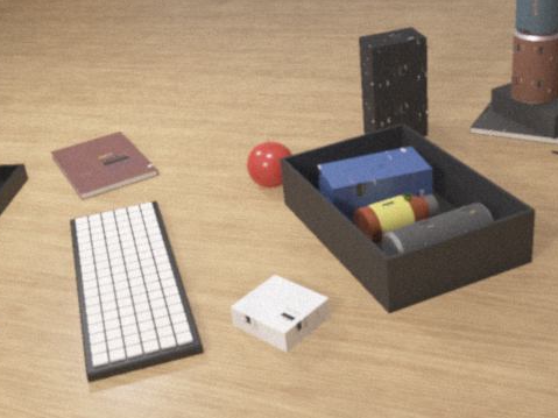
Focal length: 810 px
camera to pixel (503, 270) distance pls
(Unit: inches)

38.9 inches

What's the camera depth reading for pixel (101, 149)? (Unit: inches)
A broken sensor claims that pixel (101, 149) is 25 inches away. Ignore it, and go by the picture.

54.7 inches

